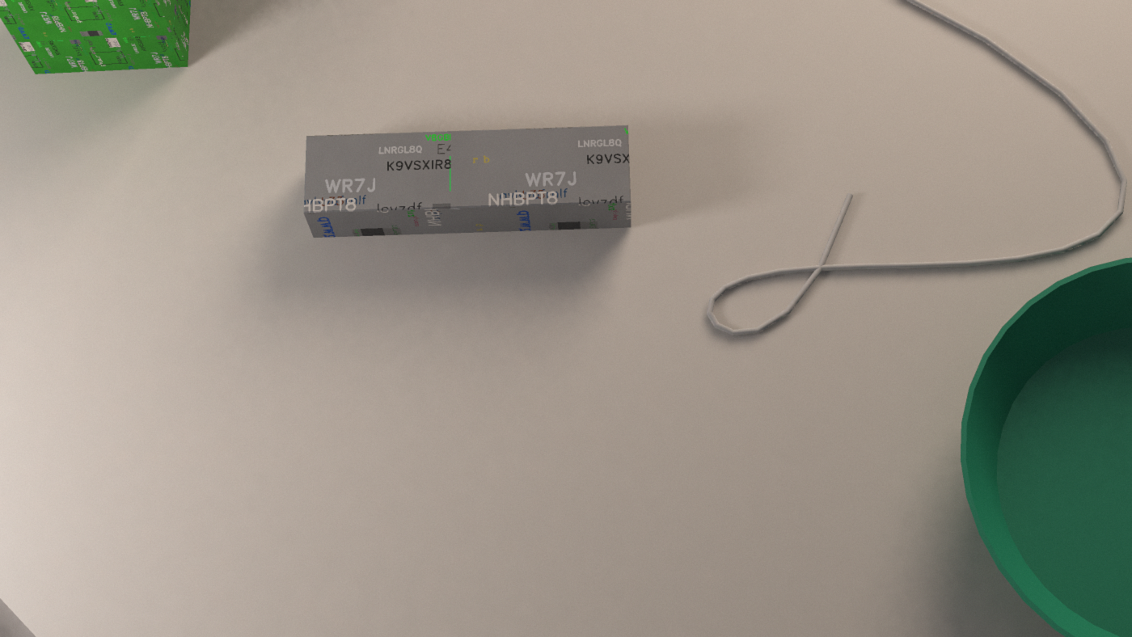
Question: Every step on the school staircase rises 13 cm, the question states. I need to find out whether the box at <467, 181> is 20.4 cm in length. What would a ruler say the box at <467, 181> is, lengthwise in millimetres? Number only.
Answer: 189

